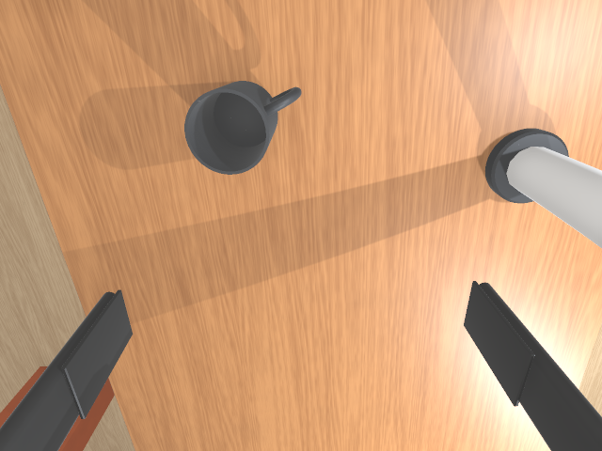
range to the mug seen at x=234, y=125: 45cm
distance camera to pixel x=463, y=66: 42cm
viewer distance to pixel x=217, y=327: 58cm
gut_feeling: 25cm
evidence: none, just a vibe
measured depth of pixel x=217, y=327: 58cm
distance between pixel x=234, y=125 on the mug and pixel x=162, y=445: 62cm
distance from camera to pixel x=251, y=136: 45cm
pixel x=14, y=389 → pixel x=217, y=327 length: 166cm
